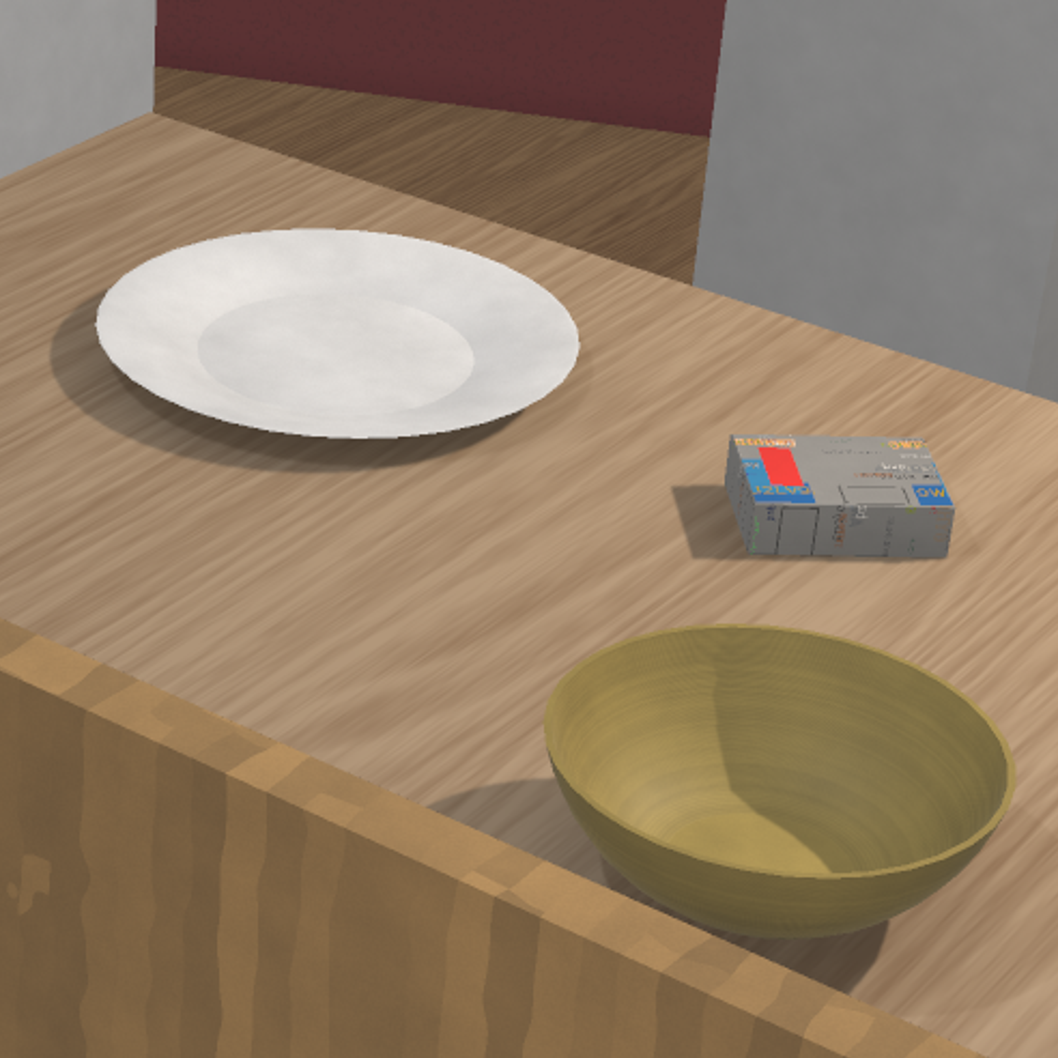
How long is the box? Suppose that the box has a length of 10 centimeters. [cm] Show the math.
True size ~ 10.0 cm (as stated)
No estimate is needed, so the answer is 10.0 cm.
